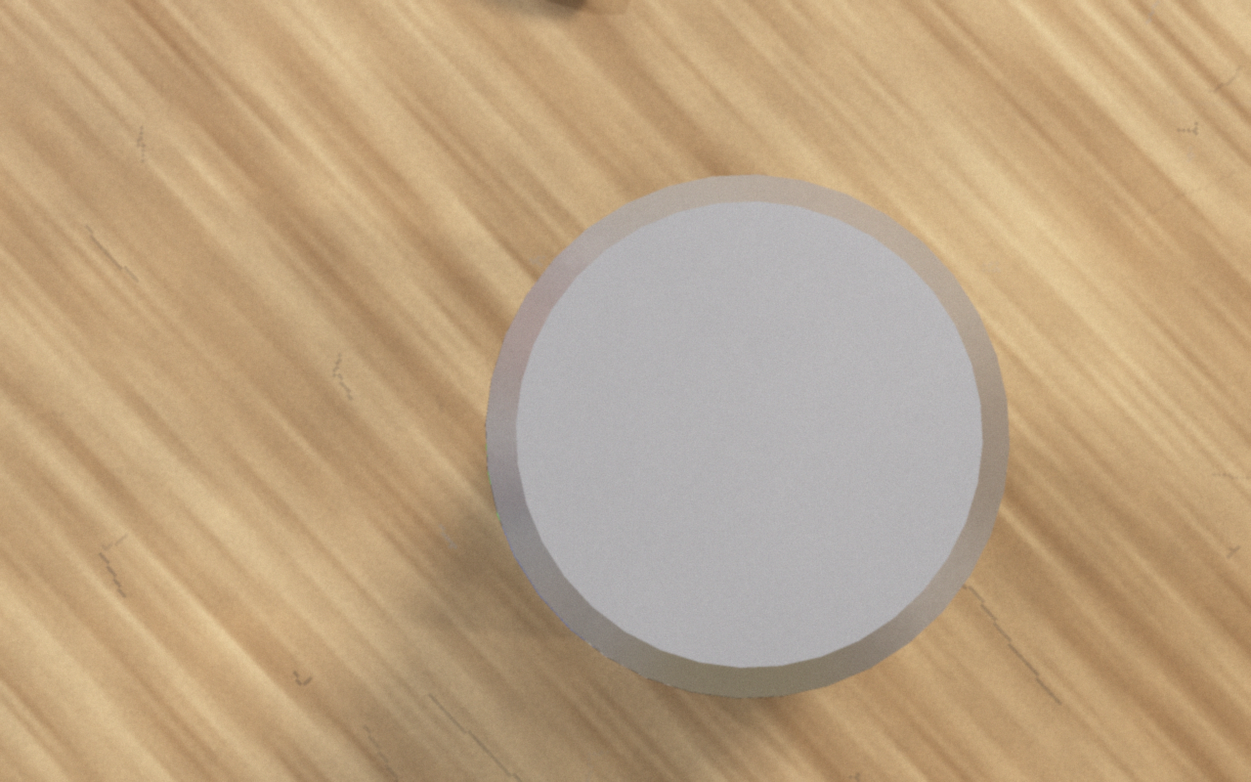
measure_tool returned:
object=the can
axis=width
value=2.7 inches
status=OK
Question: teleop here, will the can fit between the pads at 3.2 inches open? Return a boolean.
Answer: True

